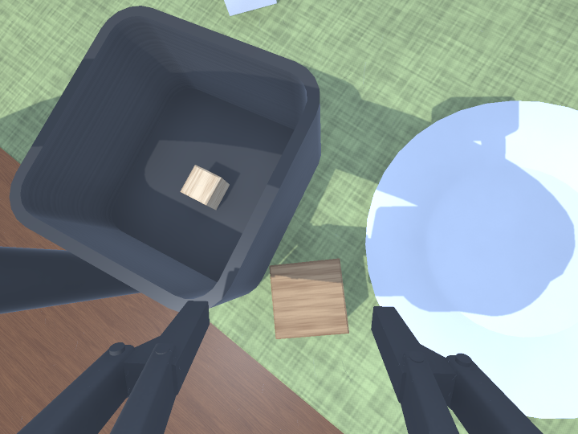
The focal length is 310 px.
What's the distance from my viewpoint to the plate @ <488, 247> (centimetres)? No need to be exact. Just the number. 22
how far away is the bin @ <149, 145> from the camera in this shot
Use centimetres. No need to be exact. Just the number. 26
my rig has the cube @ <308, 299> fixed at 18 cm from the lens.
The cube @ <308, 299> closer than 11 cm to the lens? no
